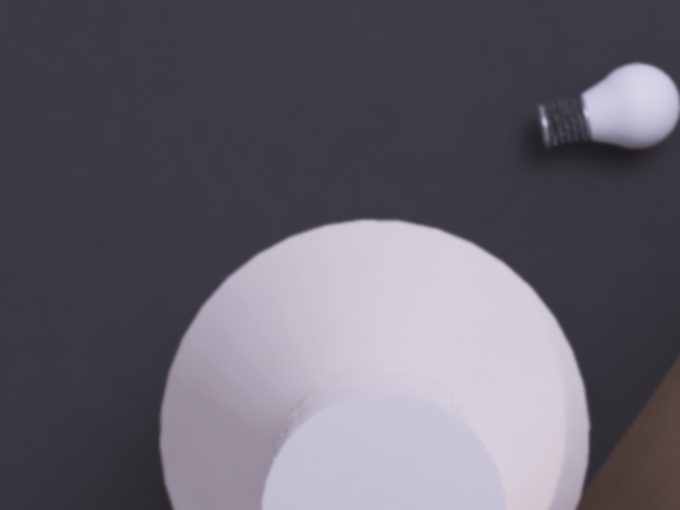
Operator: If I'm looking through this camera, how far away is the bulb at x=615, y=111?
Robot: 53.6cm
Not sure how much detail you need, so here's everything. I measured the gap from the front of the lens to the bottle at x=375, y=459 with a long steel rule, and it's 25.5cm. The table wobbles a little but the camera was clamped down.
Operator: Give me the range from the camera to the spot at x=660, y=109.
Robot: 53.5cm
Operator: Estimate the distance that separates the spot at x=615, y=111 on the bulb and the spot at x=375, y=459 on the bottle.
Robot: 29.6cm
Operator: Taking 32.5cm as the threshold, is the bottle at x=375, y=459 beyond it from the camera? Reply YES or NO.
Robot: NO
